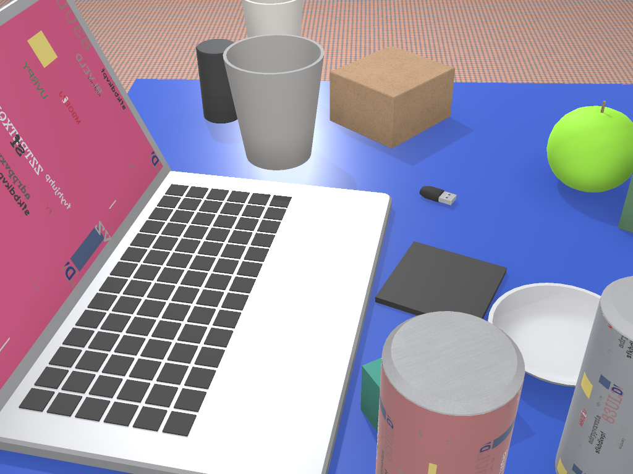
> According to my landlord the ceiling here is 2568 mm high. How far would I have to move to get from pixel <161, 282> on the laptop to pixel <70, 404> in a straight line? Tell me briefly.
approx 125 mm
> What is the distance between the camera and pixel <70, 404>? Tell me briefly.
Roughly 468 mm.
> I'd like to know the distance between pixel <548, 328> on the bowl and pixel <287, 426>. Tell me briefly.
Straight line: 203 mm.
